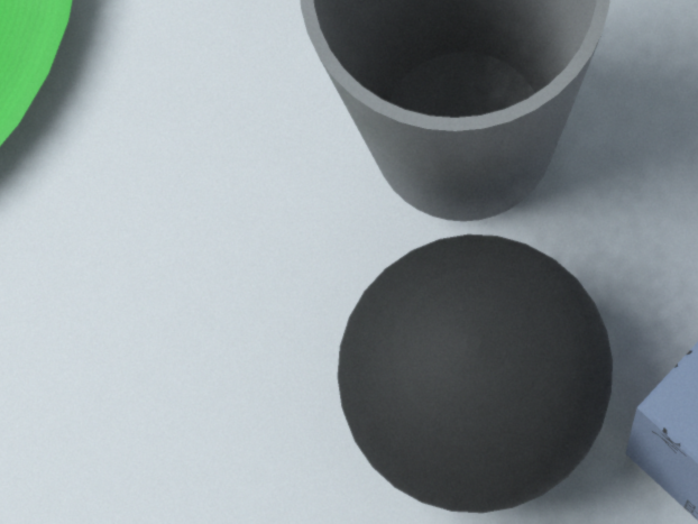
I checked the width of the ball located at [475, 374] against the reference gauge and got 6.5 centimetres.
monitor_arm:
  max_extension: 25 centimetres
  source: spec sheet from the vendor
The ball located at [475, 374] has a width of 6.5 centimetres.
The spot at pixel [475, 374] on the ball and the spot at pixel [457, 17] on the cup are 10.9 centimetres apart.
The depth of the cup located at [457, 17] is 64.1 centimetres.
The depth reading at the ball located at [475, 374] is 56.7 centimetres.
